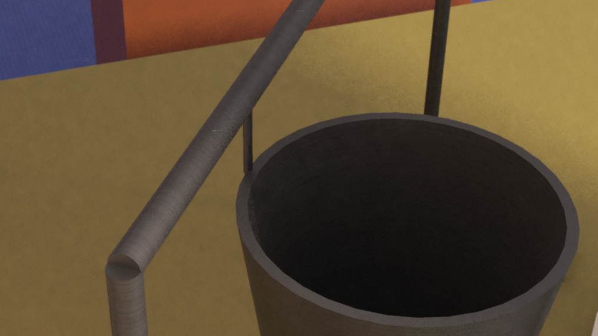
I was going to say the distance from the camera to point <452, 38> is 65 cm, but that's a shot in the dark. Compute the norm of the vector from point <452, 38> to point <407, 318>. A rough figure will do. 57 cm
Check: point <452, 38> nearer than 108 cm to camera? yes
